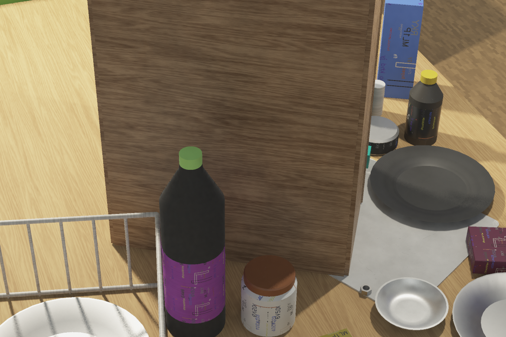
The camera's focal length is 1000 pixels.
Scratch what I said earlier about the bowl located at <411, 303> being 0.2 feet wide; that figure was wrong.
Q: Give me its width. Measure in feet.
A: 0.4 feet
